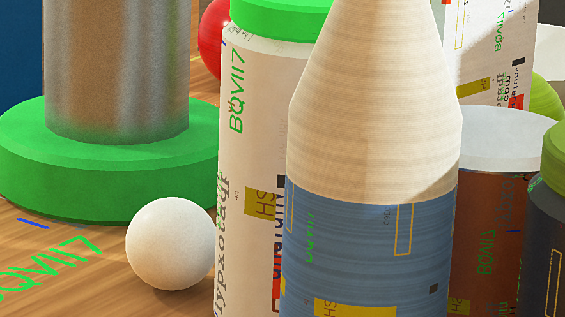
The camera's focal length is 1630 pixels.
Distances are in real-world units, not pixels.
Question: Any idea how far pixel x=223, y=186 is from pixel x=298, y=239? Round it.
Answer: ~13 cm.

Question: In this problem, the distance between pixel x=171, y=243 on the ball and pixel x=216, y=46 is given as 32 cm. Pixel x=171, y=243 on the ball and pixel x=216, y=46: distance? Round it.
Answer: 32 cm.

